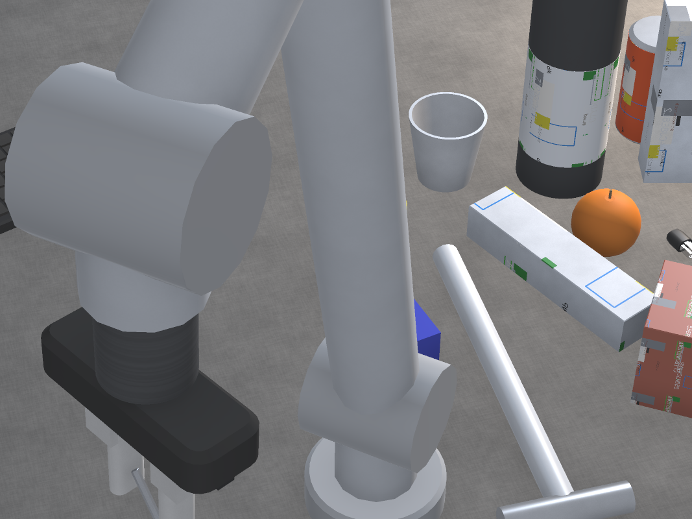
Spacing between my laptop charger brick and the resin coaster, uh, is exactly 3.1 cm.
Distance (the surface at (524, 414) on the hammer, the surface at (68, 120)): 72.6 cm
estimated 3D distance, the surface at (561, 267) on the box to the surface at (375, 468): 32.8 cm
